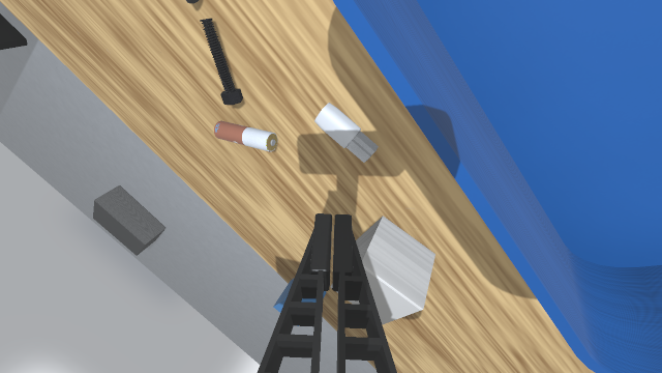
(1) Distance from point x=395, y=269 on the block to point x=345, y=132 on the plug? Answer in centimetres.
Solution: 9.4 cm
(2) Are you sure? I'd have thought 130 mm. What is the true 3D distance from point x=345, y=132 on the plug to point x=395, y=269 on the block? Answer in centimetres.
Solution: 9.4 cm
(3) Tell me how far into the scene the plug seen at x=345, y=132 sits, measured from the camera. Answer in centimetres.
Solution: 15.9 cm
